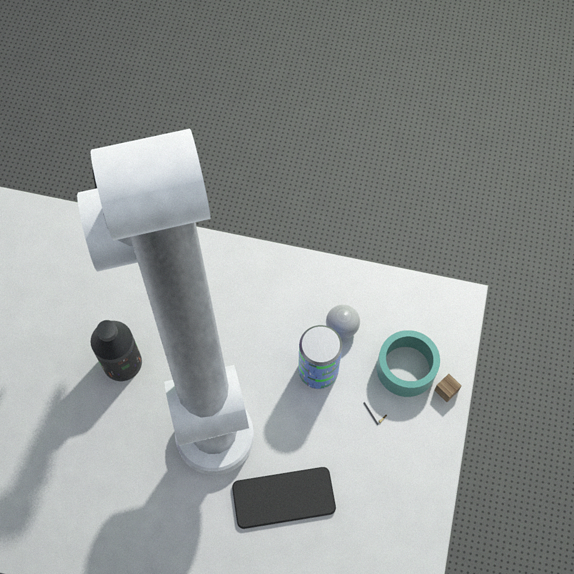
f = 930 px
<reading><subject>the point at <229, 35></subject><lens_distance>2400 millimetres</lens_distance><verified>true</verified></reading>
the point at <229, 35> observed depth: 2400 millimetres
